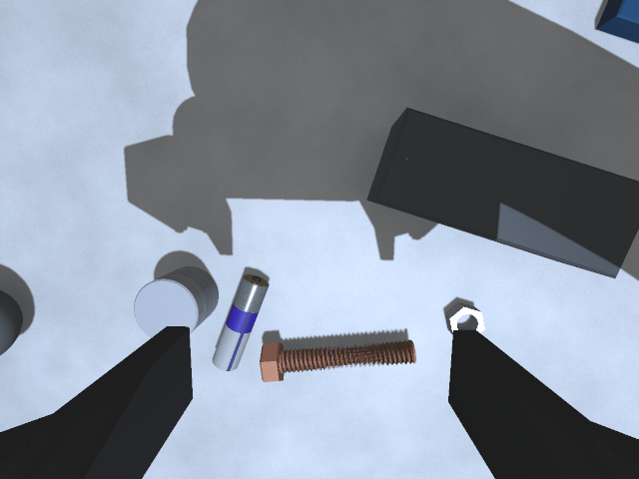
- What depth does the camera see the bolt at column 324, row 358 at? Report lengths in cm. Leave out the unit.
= 16.5
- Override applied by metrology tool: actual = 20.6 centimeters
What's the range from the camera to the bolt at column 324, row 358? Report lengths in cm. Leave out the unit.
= 20.6
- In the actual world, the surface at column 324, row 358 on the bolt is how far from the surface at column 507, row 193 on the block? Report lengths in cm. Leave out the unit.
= 14.1
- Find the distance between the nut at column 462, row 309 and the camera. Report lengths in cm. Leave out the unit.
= 20.4
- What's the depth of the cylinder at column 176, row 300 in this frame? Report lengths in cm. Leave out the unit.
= 18.7
